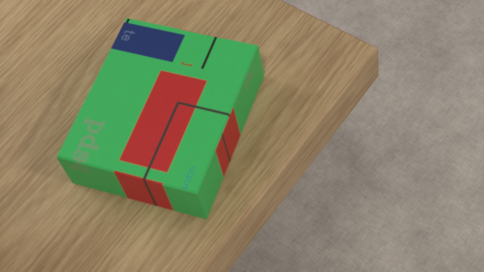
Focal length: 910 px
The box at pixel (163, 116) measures 3 in across.
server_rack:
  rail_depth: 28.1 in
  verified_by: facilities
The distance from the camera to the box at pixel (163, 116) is 17.2 in.
